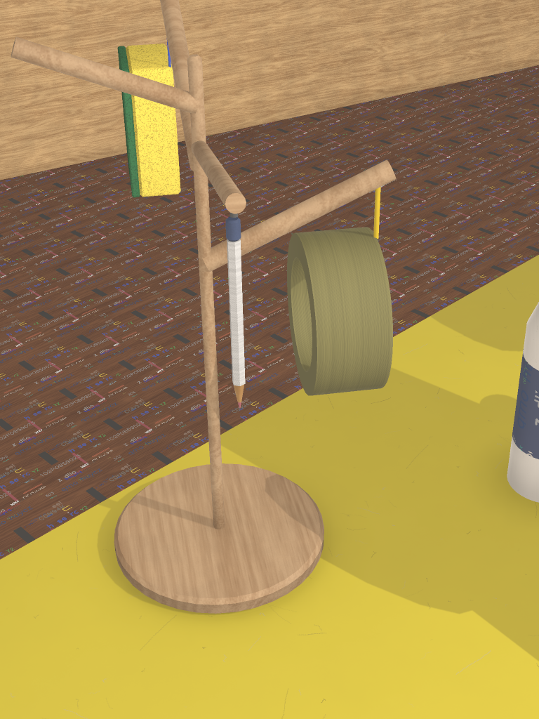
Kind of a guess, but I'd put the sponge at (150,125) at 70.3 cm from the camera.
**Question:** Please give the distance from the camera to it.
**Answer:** 80.1 cm.

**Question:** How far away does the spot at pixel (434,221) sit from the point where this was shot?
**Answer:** 316.2 cm.

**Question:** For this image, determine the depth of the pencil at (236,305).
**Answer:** 52.5 cm.

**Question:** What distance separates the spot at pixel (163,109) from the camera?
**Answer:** 79.6 cm.

